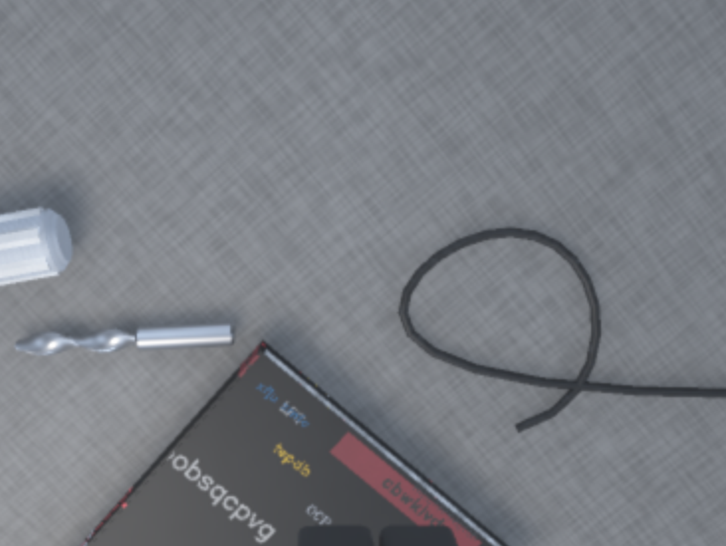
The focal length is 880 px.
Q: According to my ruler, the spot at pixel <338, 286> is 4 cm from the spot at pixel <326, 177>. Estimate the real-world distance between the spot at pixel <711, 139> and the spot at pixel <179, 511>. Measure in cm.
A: I get 23.3 centimetres.
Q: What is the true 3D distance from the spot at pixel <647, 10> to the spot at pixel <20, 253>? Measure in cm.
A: Straight line: 23 centimetres.
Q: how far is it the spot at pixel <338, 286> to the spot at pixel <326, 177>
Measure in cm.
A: The answer is 4 centimetres.
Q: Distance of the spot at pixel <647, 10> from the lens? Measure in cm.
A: The camera is 31.2 centimetres from the spot at pixel <647, 10>.
